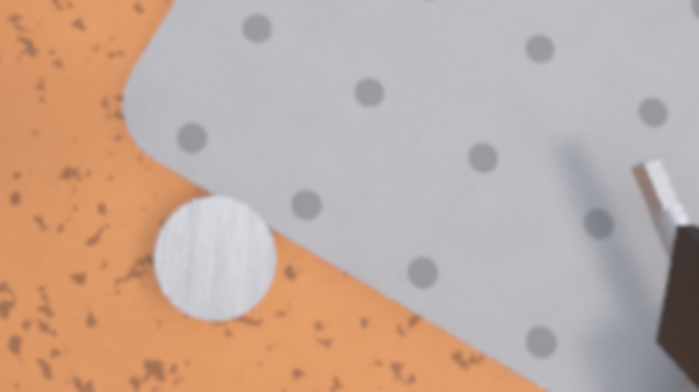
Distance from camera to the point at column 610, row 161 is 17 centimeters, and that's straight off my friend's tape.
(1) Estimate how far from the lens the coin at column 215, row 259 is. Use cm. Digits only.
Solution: 15.5
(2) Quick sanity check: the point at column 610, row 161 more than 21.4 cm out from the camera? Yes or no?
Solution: No.
